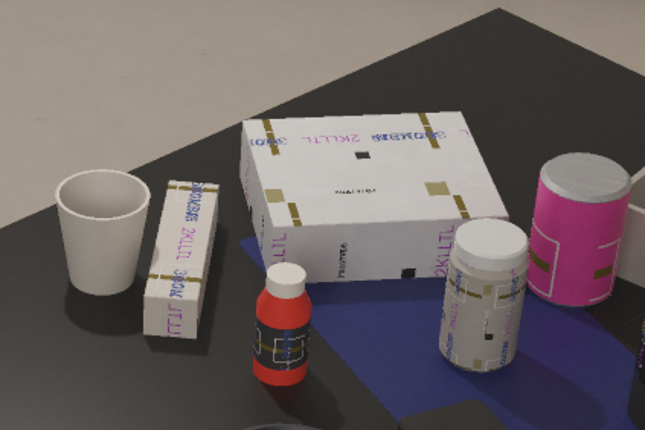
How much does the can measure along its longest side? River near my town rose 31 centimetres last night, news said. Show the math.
Distance from the camera ≈ 171.9 cm
Edges: (565, 304), (590, 154)
Apparent span = sqrt((590 - 565)^2 + (304 - 154)^2) = 152 px
Focal length ≈ 2090 px
Actual span = distance from the camera * apparent span / focal length = 171.9 * 152 / 2090 = 12.5 cm
